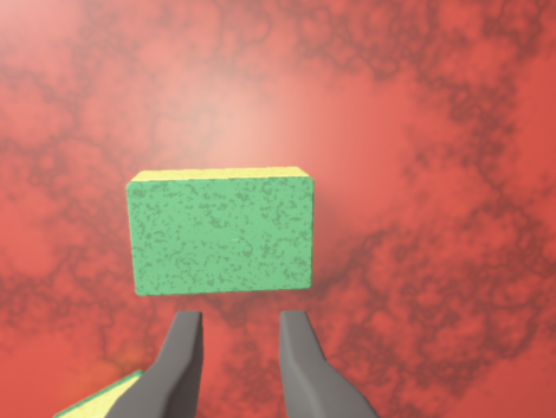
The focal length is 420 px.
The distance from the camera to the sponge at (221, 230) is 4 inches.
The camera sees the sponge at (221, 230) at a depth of 4 inches.
